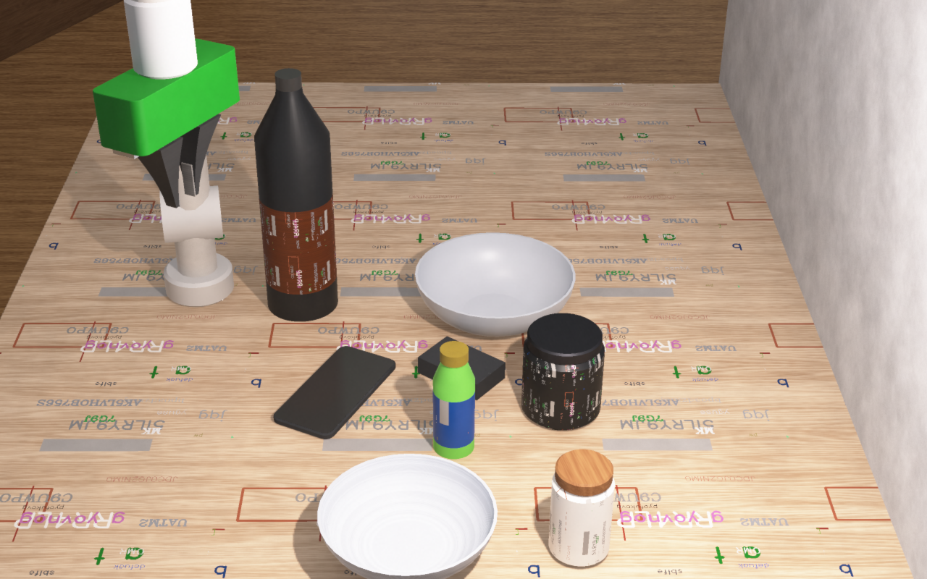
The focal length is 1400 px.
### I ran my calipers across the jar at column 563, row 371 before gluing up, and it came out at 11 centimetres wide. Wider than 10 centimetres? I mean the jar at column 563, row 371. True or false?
True

